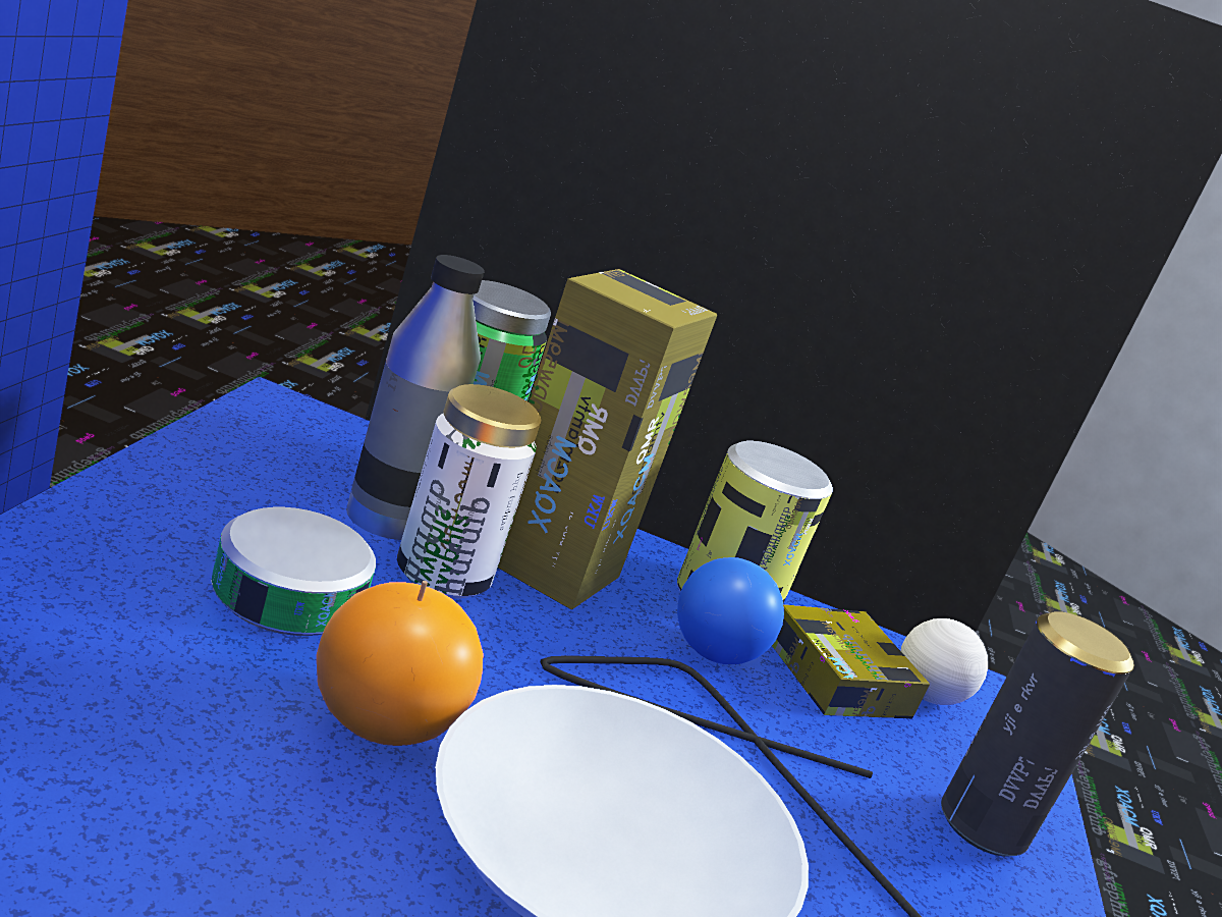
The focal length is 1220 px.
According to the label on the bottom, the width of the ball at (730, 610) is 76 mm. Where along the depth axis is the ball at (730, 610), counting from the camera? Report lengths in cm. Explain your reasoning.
True span ≈ 7.6 cm (your figure)
Edge pixels: (692, 573), (768, 648)
Apparent span = √((768 - 692)² + (648 - 573)²) = 107 px
Depth = focal length · true span / apparent span = 1220 · 7.6 / 107 = 86.7 cm
